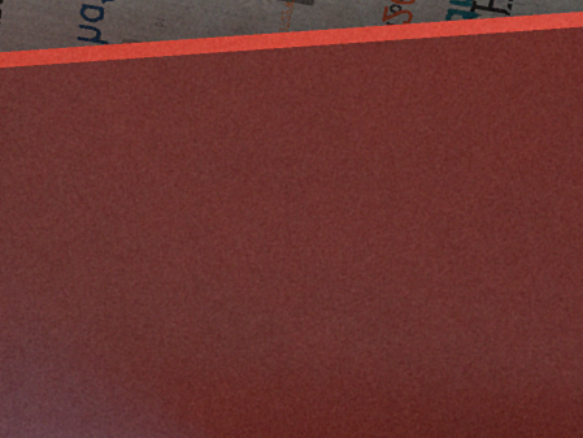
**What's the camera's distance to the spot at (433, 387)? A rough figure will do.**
0.94 m

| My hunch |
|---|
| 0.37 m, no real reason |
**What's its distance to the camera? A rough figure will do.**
0.94 m

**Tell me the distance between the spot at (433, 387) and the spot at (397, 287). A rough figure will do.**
0.03 m

